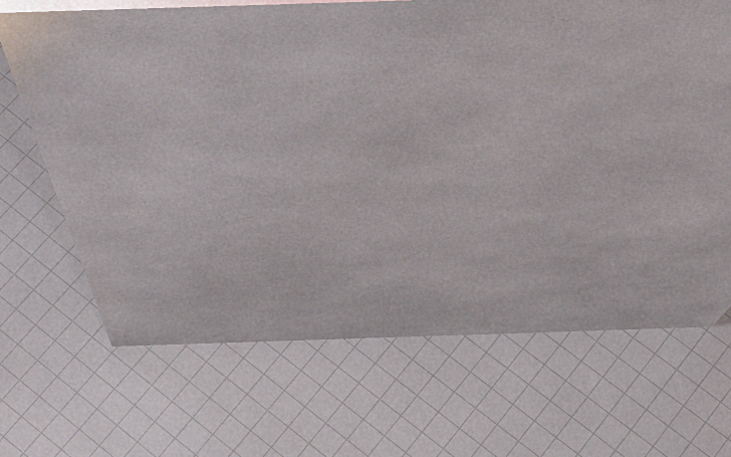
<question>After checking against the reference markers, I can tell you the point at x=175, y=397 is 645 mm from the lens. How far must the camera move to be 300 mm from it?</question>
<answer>Going by the figure you gave, it's 345 mm.</answer>
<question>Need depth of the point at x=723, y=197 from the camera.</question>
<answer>The depth is 526 mm.</answer>
